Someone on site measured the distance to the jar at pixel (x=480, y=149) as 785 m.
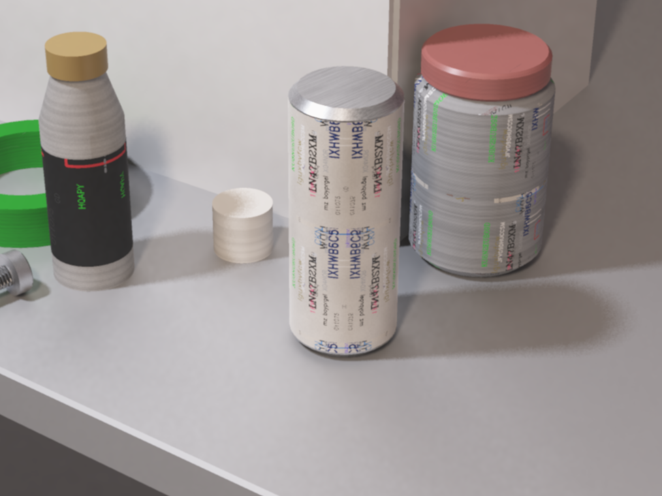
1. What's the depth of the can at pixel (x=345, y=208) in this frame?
720 millimeters.
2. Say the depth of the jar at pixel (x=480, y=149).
785 m can't be right. It looks like about 785 millimeters.
